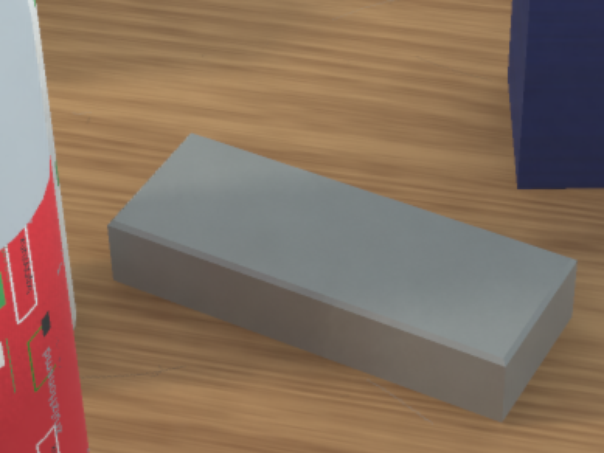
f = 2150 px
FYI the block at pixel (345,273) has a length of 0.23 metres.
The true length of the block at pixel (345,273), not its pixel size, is 0.23 metres.
